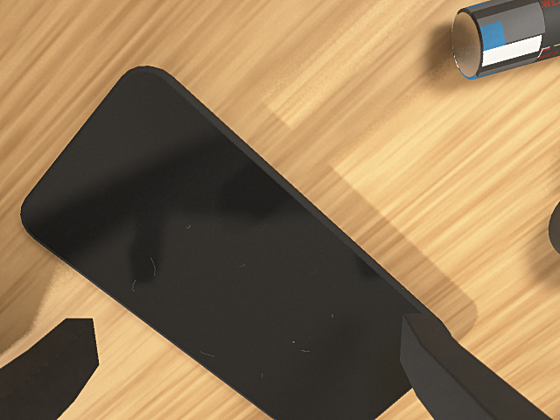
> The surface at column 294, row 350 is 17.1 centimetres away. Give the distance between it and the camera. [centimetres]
17.1 centimetres
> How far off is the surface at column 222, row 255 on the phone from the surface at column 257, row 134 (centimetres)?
4.7 centimetres
